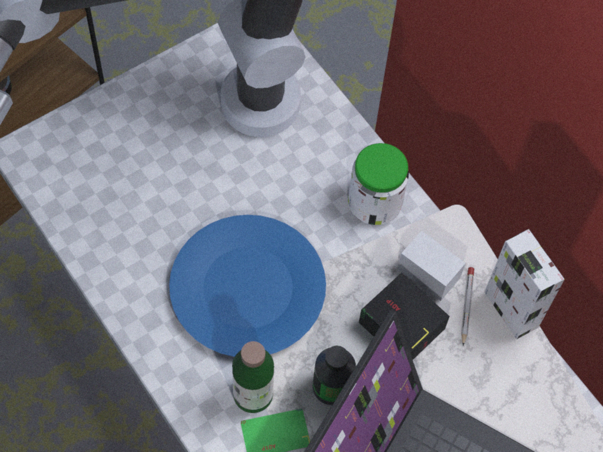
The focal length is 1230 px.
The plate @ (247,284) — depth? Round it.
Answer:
Roughly 1.7 m.
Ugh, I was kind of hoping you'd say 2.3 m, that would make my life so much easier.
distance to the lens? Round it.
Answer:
Roughly 1.7 m.
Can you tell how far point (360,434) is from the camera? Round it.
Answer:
Roughly 1.5 m.
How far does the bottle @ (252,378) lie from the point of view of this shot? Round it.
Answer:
Roughly 1.6 m.
